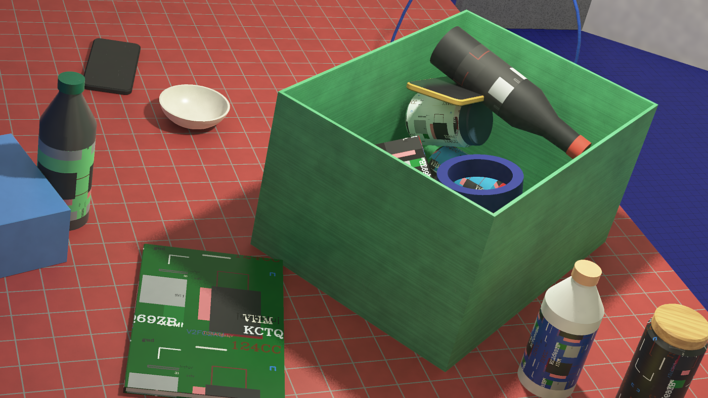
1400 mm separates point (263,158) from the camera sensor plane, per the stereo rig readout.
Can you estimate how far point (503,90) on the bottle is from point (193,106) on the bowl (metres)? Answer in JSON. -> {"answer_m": 0.39}
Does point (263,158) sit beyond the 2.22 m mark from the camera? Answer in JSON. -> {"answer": false}
